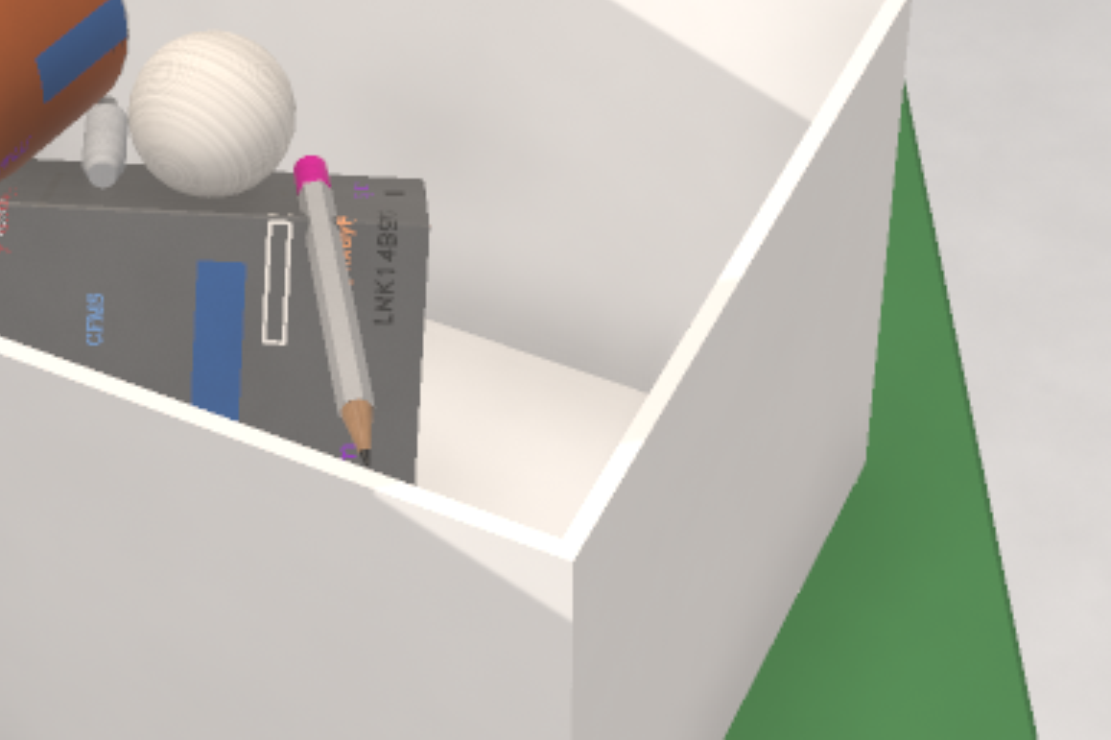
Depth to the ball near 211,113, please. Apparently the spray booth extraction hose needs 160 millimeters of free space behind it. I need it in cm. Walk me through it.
Real size ≈ 4.1 cm
Endpoints: (130, 115), (295, 115)
Size in pixels = 295 - 130 = 165 px
Focal length ≈ 2950 px
Depth = focal length × real size / size in pixels = 2950 × 4.1 / 165 = 73.3 cm
